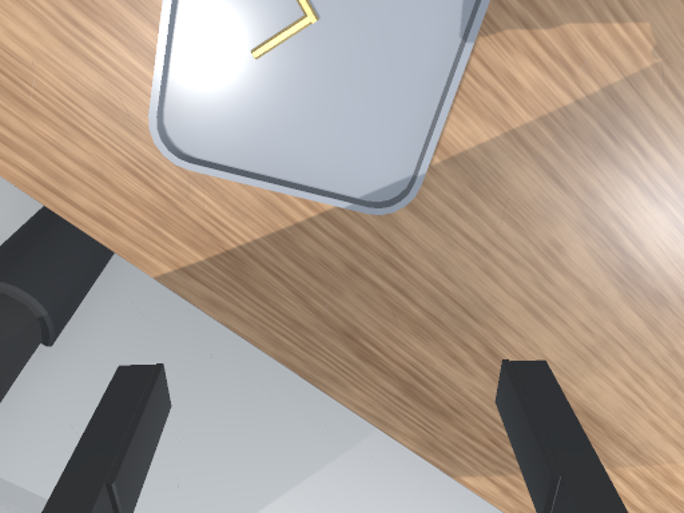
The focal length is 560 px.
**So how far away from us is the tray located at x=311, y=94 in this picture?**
About 0.405 m

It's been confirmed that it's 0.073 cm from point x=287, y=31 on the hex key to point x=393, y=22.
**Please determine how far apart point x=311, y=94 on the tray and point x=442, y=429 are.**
About 0.364 m

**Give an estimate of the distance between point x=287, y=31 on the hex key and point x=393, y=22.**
That 0.073 cm doesn't fit this picture. I'd estimate 0.073 m.

